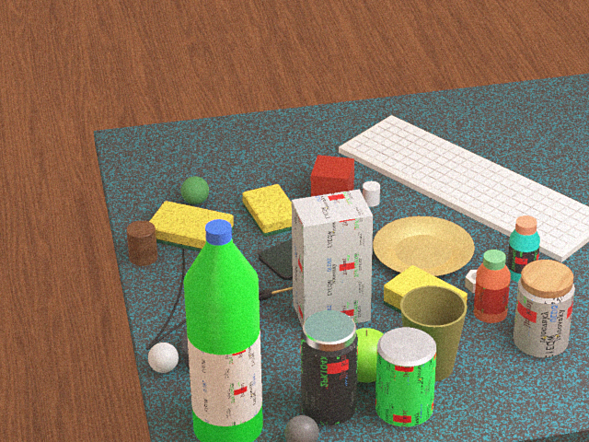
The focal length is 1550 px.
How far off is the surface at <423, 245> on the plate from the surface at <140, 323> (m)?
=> 0.44 m
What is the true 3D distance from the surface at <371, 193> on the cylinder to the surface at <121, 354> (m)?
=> 1.17 m
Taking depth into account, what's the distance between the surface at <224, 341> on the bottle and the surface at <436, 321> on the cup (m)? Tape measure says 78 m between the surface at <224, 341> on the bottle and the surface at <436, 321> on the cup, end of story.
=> About 0.35 m, going by the photo. Is 78 m a typo?
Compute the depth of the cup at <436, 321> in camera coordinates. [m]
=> 2.05 m
